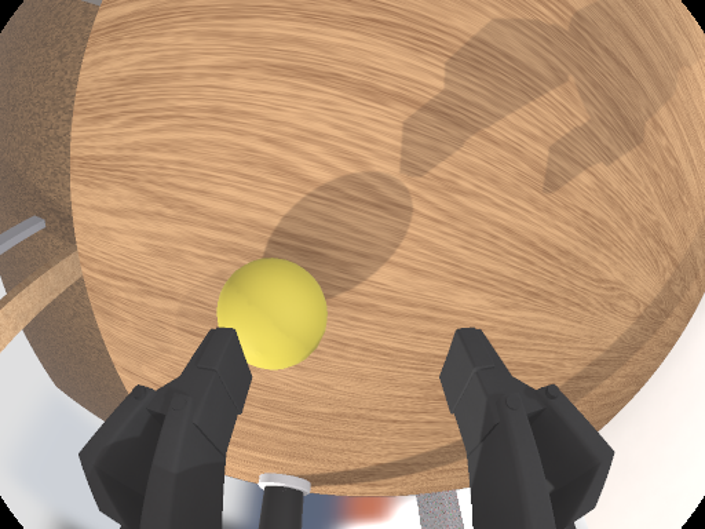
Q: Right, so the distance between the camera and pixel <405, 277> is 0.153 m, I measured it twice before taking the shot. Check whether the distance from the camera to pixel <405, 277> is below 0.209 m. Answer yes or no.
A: yes
